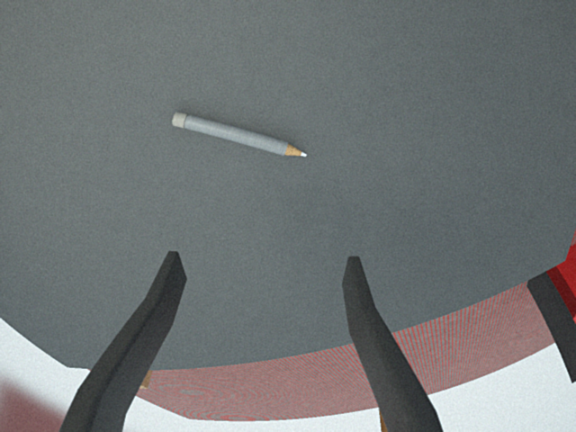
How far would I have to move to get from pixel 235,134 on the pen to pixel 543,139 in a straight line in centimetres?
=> 27.4 centimeters
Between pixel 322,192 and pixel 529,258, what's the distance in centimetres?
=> 30.5 centimeters
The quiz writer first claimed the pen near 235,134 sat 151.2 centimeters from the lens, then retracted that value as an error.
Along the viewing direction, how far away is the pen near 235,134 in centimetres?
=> 19.3 centimeters
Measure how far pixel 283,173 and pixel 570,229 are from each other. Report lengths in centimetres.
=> 38.4 centimeters
